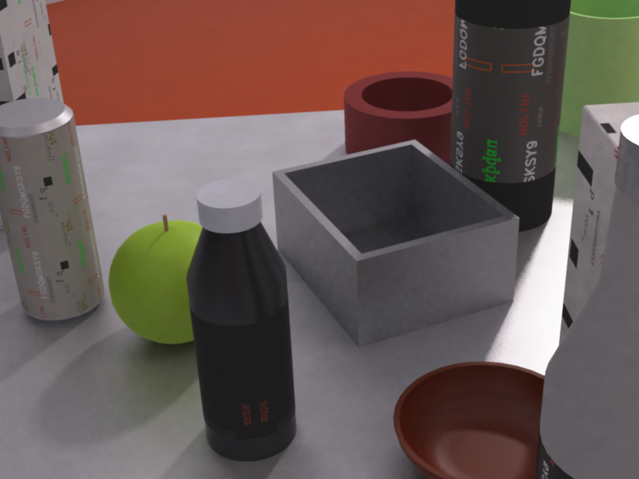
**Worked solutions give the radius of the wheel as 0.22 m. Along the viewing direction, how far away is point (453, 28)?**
About 3.077 m.

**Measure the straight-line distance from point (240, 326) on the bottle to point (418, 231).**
About 0.264 m.

